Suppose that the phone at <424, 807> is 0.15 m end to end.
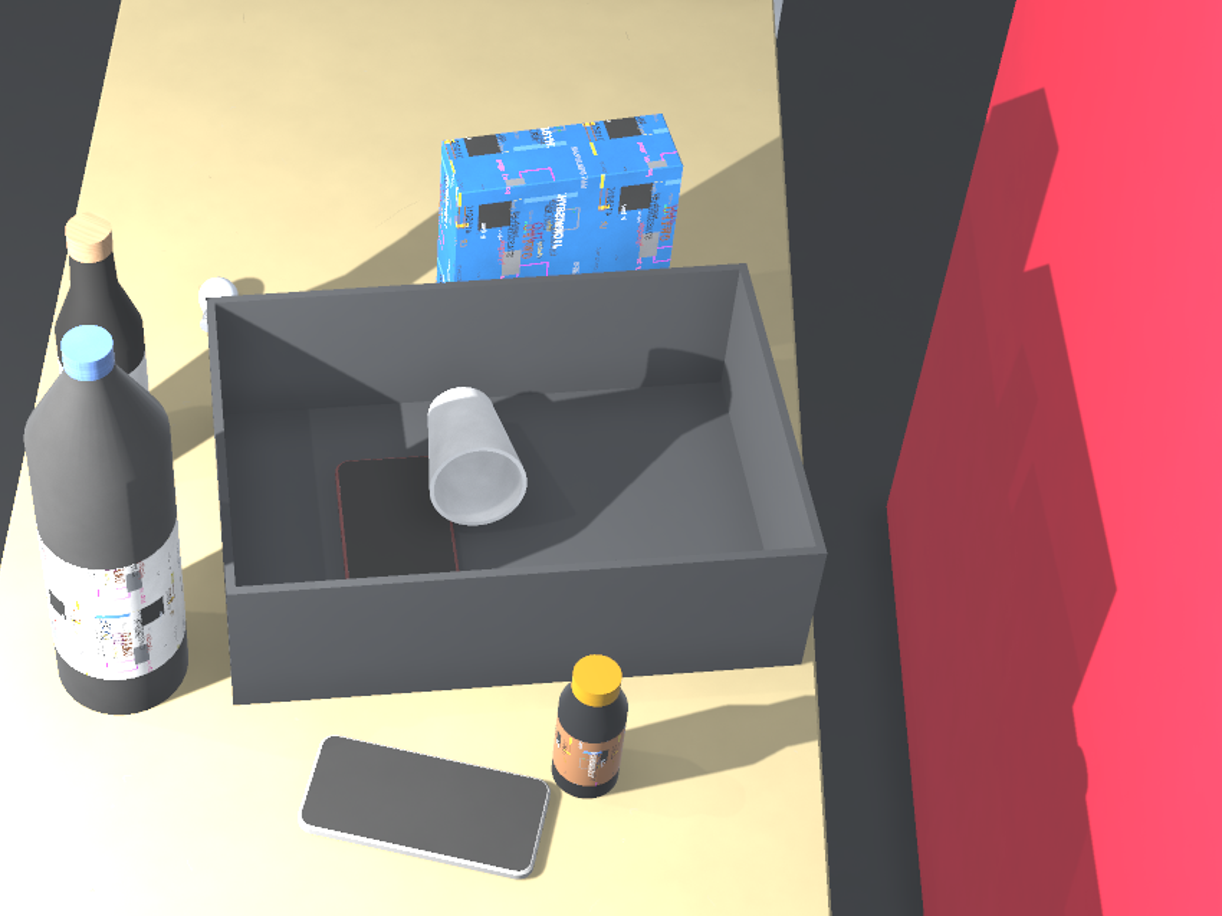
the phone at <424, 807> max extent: 0.15 m
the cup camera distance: 1.74 m
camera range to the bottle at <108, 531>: 1.48 m
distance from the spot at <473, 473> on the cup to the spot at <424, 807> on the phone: 0.28 m
